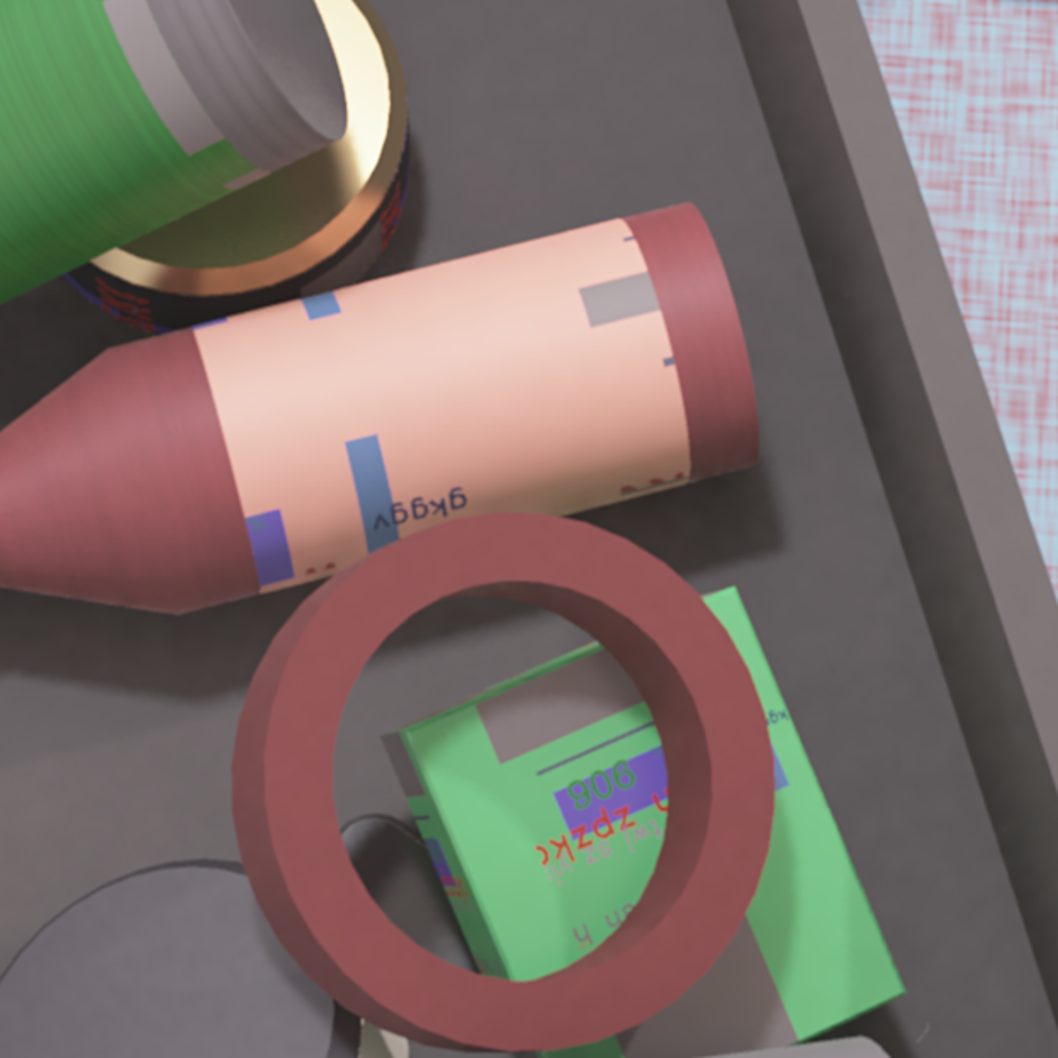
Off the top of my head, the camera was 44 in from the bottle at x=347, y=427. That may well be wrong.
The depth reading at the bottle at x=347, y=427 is 31.9 in.
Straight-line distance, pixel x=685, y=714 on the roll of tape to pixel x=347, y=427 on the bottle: 3.7 in.
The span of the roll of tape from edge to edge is 4.1 in.
